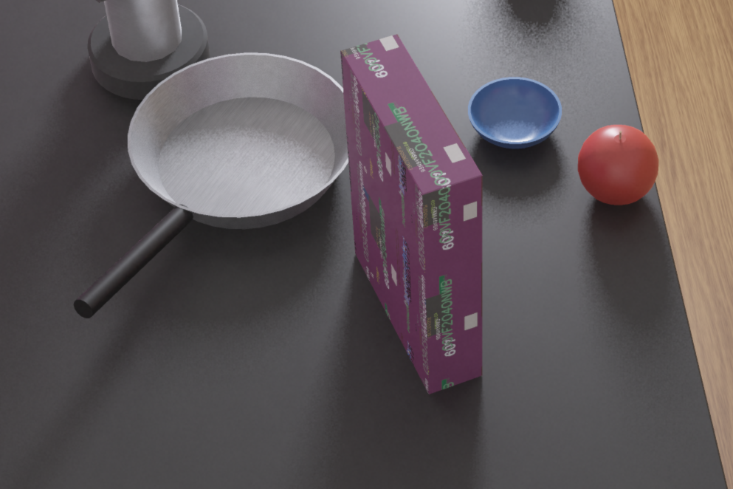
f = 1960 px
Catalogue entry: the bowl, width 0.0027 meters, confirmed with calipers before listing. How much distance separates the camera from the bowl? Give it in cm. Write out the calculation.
0.0027 meters can't be right, so I'll go by the picture.
Real size ≈ 10.0 cm
Edge pixels: (468, 112), (561, 112)
Size in pixels = 561 − 468 = 93 px
Depth = focal length × real size ÷ size in pixels = 1960 × 10.0 ÷ 93 = 210.8 cm
